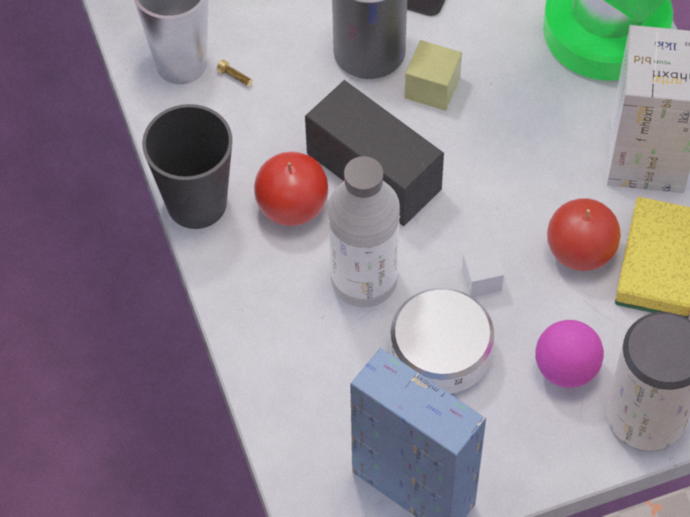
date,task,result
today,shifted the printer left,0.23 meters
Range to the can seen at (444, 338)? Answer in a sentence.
The range from the camera to the can seen at (444, 338) is 1.54 meters.
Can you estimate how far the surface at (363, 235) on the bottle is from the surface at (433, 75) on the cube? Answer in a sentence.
A straight line from the surface at (433, 75) on the cube to the surface at (363, 235) on the bottle would be 0.23 meters long.
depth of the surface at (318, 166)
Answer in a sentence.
The z-distance from the camera to the surface at (318, 166) is 1.6 meters.
